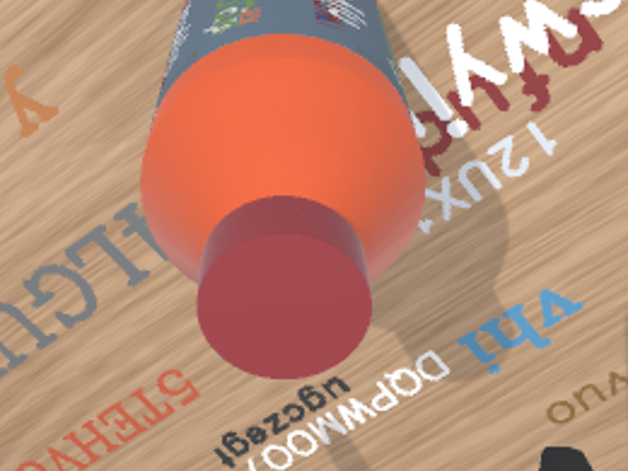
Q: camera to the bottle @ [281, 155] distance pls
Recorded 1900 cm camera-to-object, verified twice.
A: 1900 cm can't be right. It looks like about 19 cm.
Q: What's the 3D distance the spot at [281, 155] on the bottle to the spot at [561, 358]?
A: roughly 20 cm
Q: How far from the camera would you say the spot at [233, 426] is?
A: roughly 37 cm
